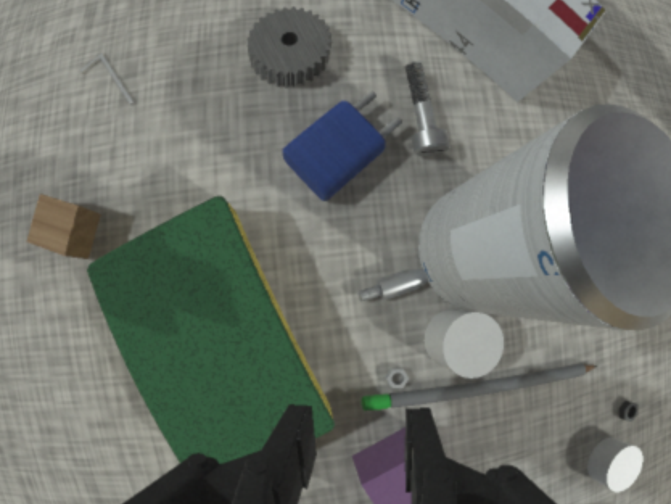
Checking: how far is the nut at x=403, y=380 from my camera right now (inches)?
about 7.8 inches

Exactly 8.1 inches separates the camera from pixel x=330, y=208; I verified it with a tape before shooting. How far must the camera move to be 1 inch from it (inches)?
7.1 inches

